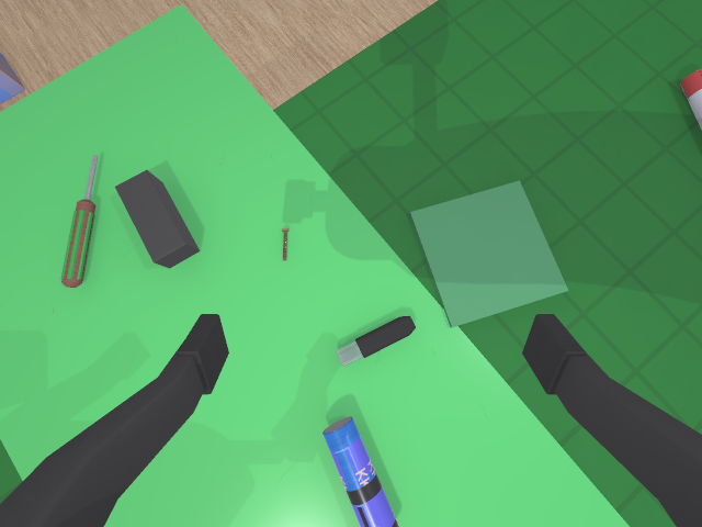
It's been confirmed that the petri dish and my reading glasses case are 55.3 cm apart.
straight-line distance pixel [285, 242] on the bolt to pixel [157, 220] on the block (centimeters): 8.8
